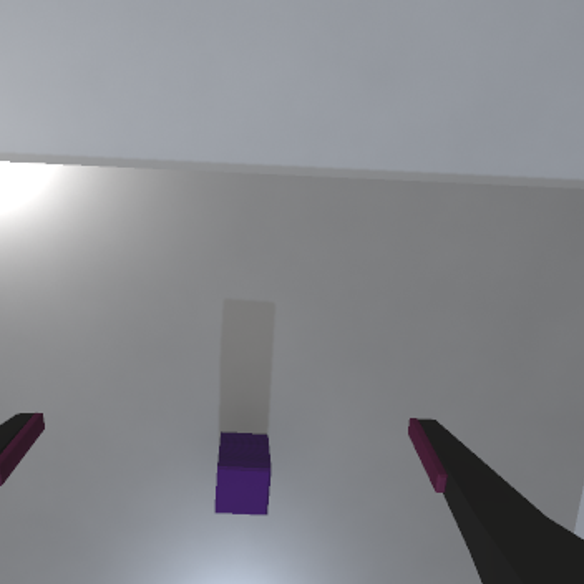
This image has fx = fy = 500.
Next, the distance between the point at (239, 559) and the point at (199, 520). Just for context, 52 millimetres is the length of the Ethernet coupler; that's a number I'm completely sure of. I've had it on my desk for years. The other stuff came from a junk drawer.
31 millimetres.
